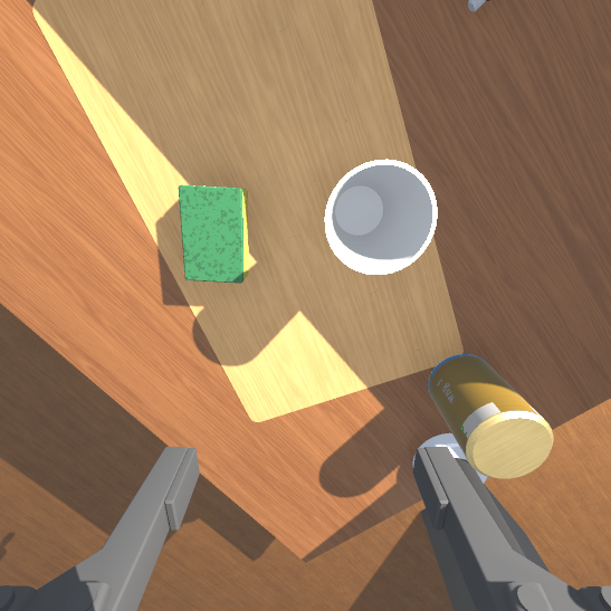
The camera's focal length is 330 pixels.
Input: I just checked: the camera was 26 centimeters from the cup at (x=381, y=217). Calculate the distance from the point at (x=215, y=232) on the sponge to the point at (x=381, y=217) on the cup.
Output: roughly 12.9 centimeters
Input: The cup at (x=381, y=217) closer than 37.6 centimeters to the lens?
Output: yes
